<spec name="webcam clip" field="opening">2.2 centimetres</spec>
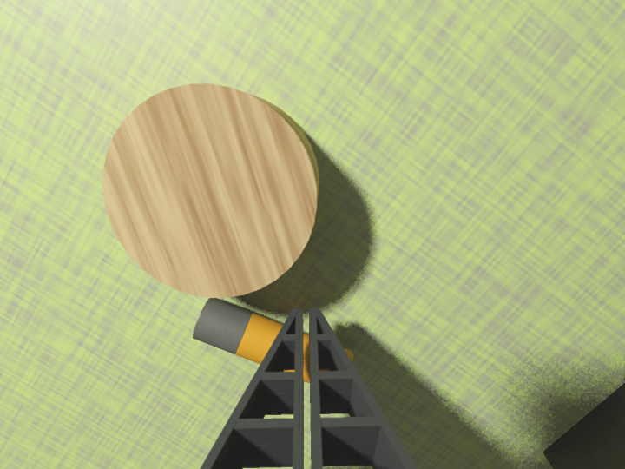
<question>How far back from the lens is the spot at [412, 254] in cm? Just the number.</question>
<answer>13</answer>
